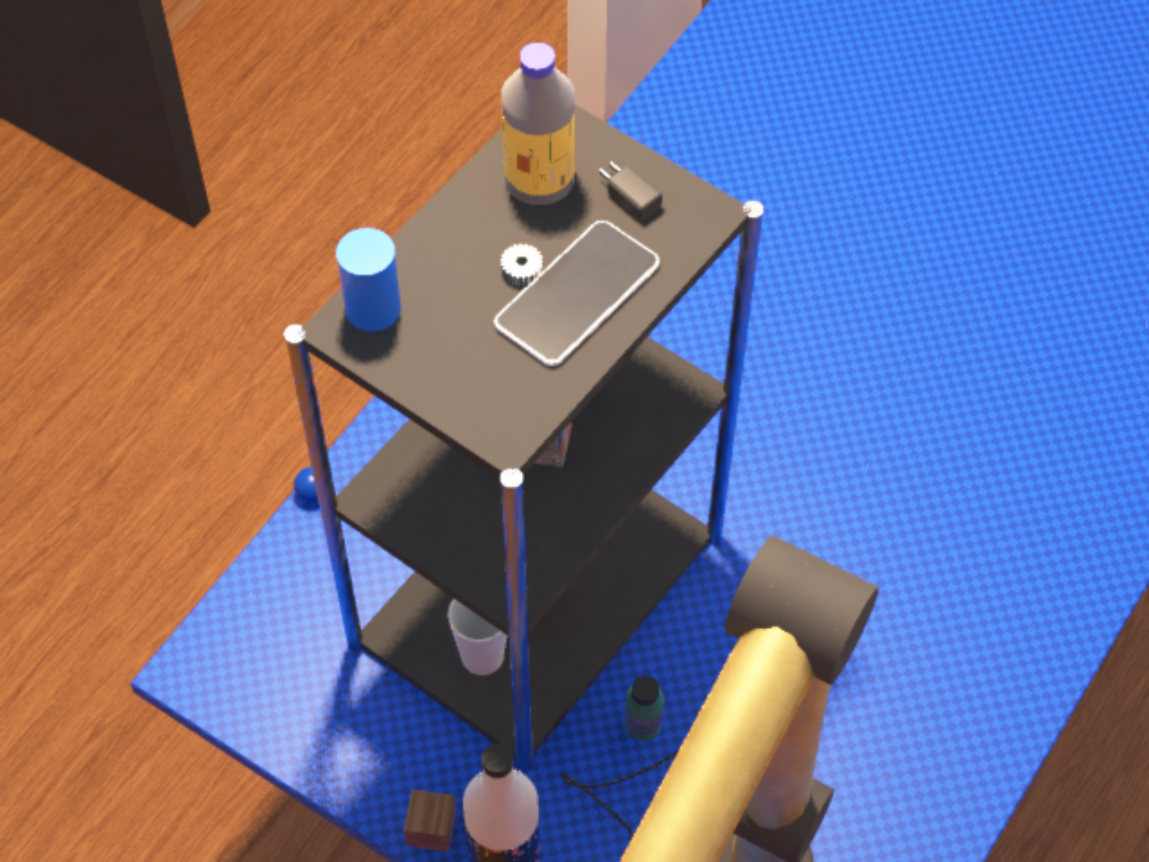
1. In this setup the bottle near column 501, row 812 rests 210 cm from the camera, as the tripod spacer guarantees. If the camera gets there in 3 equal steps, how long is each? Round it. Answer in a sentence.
That would be 70 cm.
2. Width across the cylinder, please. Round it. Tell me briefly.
5 cm
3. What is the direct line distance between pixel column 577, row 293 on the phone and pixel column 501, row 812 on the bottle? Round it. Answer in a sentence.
I get 54 cm.
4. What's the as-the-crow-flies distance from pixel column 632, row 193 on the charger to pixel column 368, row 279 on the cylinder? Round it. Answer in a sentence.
I get 28 cm.
